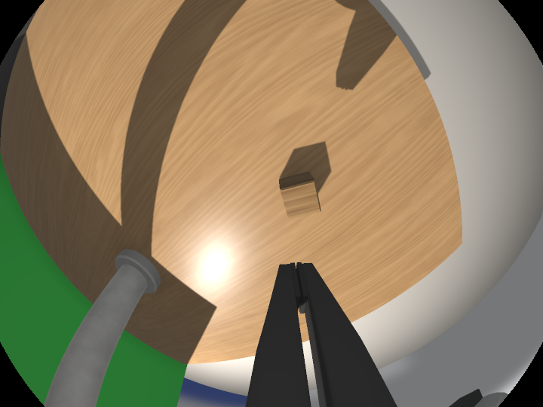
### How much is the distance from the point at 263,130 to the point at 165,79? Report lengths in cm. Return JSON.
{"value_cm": 12.4}

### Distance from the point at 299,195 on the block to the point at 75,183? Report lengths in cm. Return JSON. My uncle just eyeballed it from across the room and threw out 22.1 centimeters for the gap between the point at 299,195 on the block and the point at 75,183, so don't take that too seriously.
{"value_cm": 36.2}

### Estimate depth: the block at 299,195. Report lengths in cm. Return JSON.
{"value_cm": 16.9}

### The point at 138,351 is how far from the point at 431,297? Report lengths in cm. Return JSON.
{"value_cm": 233.8}

